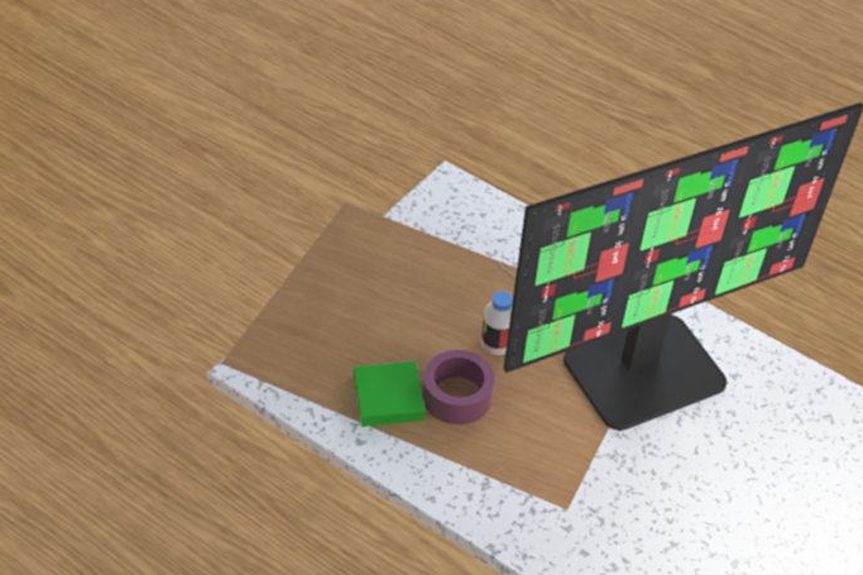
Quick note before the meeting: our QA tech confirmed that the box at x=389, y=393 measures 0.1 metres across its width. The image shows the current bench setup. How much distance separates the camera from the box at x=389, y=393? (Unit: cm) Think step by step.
Real span: about 10.0 cm (from the question)
Edge pixels: (358, 396), (421, 390)
Apparent span = sqrt((421 - 358)^2 + (396 - 390)^2) = 63 px
Focal length: about 1340 px
Depth = focal length * real span / apparent span = 1340 * 10.0 / 63 = 212.7 cm
